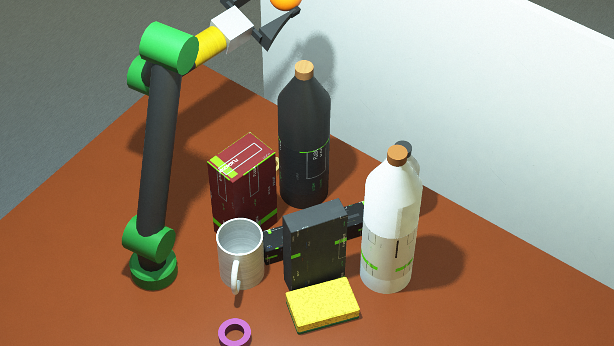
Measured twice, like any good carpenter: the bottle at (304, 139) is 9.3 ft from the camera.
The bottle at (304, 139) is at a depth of 9.3 ft.
